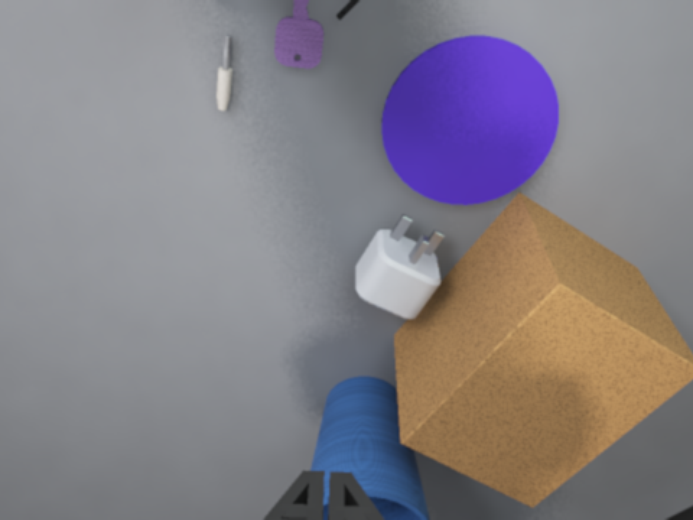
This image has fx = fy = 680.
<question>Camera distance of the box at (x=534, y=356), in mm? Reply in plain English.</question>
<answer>Its depth is about 344 mm.</answer>
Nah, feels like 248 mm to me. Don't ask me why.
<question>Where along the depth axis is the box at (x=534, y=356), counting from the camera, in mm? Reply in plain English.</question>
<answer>The box at (x=534, y=356) sits about 344 mm away.</answer>
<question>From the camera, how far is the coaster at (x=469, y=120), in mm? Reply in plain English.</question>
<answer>The coaster at (x=469, y=120) sits about 378 mm away.</answer>
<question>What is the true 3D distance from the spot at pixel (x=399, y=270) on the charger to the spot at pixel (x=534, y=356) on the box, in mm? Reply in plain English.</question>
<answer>The distance is about 89 mm.</answer>
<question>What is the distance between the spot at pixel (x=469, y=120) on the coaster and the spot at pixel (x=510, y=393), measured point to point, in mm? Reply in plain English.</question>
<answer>That's roughly 149 mm.</answer>
